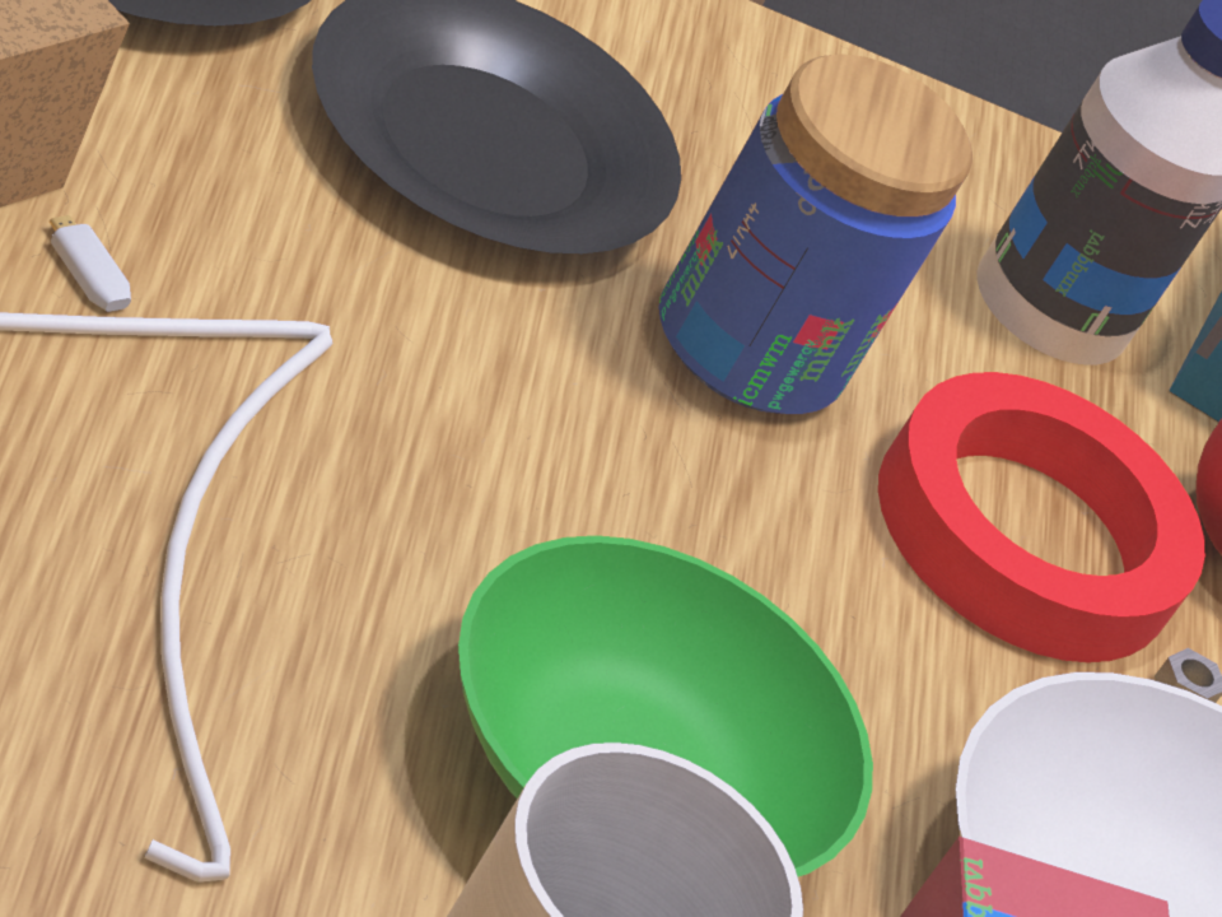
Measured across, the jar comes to 71 mm.
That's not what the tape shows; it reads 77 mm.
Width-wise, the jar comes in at 77 mm.
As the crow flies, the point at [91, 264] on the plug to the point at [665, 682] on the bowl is 247 mm.
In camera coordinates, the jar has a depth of 1313 mm.
